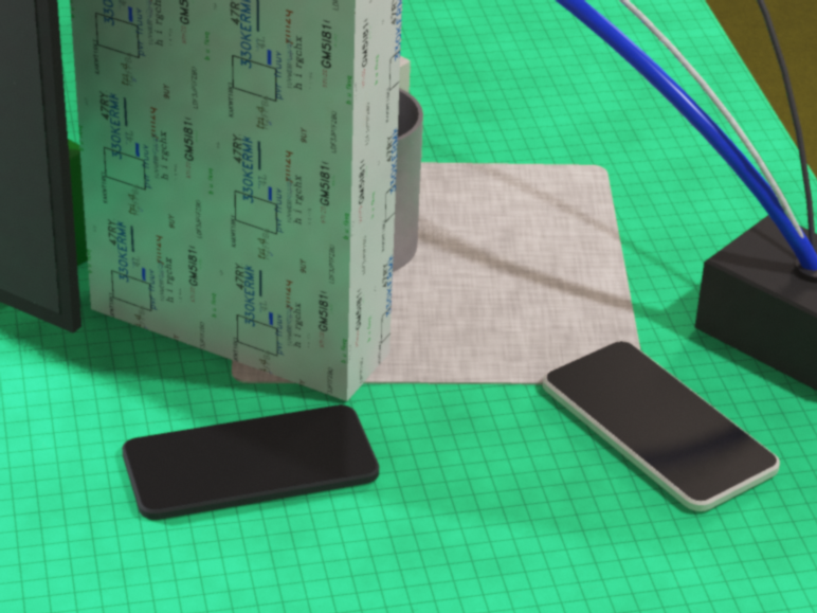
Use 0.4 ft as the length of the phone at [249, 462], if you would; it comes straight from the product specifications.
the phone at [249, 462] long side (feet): 0.4
